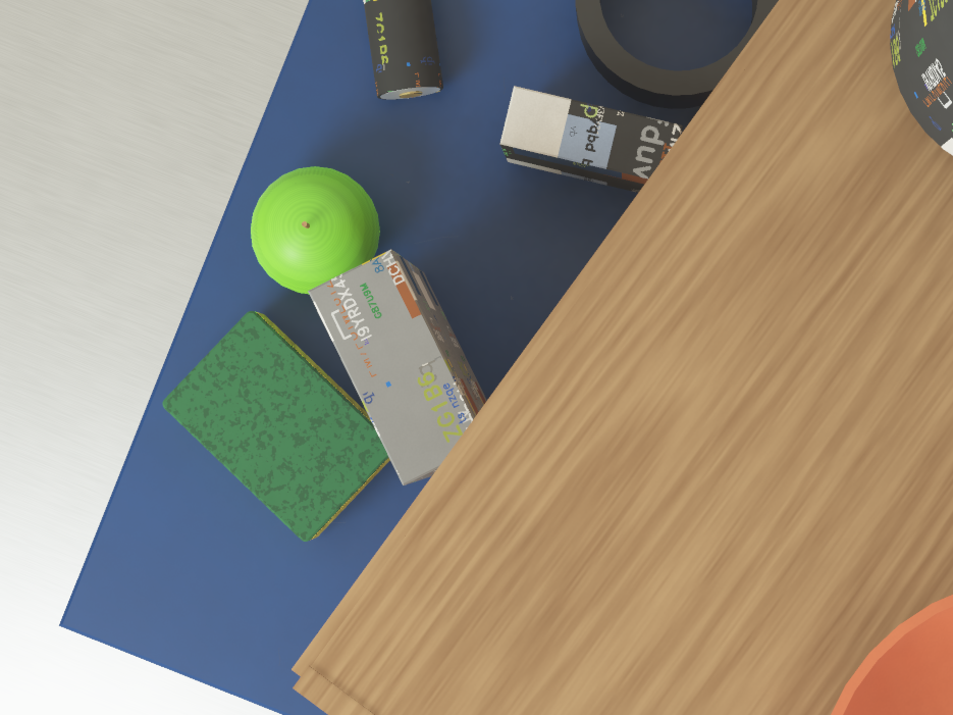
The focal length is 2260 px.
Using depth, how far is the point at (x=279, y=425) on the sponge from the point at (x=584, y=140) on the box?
approx. 20.2 centimetres
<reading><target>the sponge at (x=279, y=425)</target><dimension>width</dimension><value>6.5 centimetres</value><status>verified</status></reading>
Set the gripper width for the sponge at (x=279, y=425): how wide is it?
6.5 centimetres
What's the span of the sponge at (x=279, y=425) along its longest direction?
approx. 9.9 centimetres
